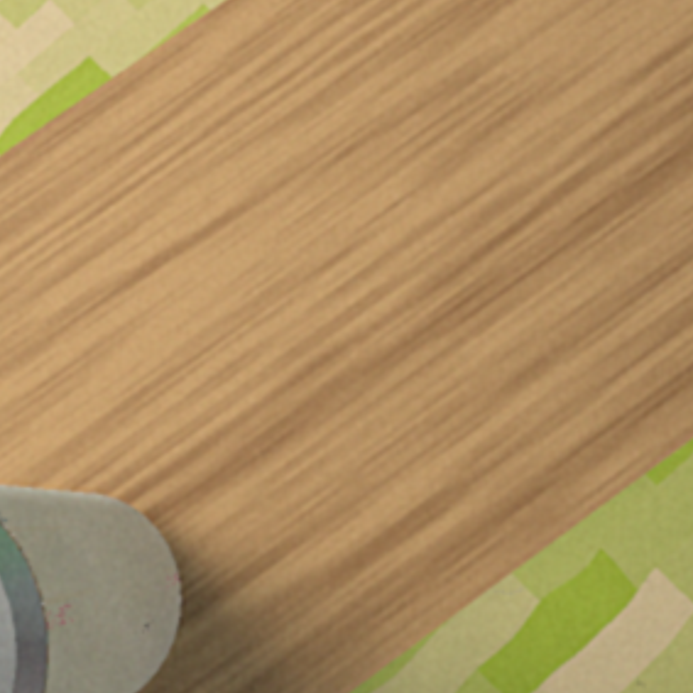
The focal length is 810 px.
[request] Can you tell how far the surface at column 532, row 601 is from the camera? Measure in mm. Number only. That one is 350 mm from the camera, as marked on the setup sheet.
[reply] 350
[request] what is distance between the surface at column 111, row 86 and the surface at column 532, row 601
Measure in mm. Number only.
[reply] 313
